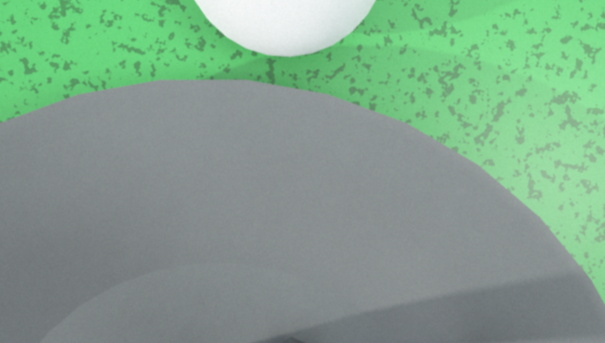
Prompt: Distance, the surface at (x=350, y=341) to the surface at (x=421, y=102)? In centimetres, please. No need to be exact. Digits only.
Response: 7

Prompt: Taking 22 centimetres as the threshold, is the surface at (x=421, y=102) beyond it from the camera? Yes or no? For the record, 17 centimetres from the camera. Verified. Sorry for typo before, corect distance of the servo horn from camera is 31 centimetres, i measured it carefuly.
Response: no

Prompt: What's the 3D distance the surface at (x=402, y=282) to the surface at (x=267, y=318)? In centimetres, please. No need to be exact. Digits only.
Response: 4

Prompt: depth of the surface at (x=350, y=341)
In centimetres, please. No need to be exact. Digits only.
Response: 17

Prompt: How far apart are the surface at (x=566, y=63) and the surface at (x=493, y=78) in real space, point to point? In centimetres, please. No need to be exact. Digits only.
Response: 2

